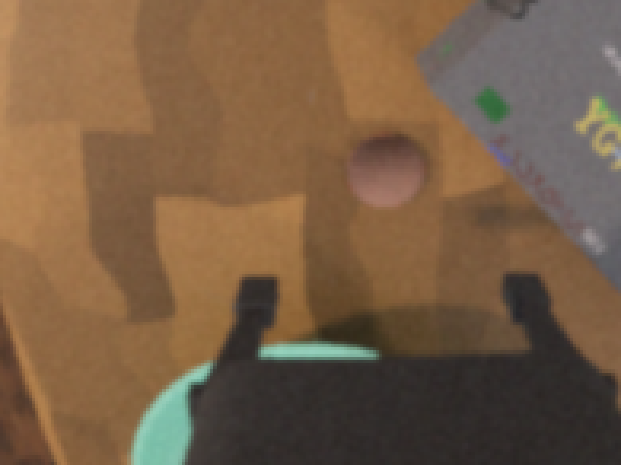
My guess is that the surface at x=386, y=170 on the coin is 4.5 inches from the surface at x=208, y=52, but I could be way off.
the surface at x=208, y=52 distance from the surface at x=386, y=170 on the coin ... 2.7 inches
